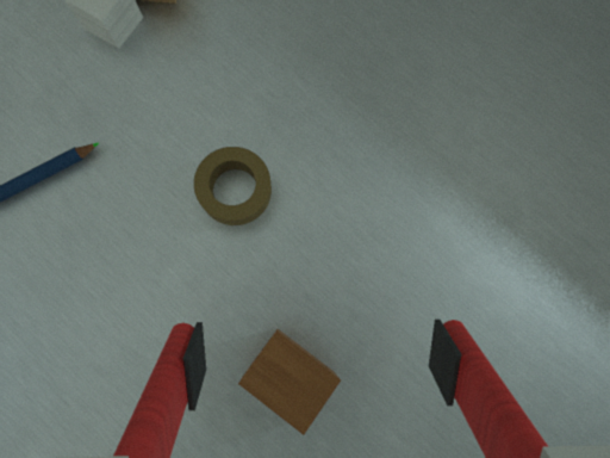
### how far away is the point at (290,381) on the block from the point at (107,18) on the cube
27.7 cm

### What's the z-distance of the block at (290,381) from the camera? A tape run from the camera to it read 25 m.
About 24.8 cm, going by the photo. Is 25 m a typo?

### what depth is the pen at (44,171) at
29.1 cm

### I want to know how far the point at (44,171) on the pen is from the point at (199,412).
19.7 cm

